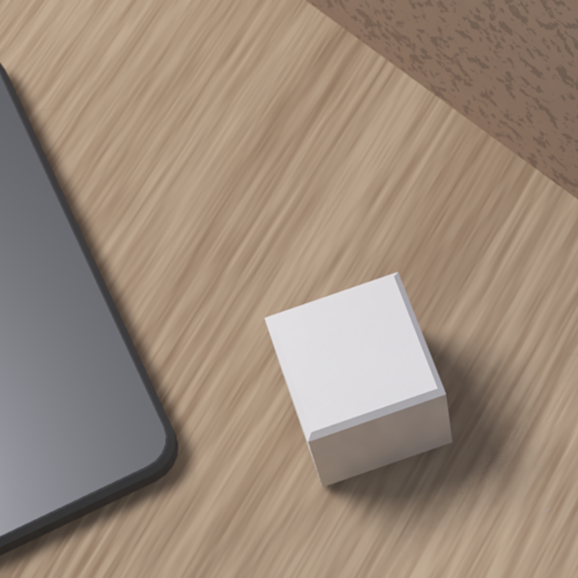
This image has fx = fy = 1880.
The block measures 1.3 inches across.
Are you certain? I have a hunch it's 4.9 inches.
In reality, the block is 1.3 inches wide.
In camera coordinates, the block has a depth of 17.6 inches.
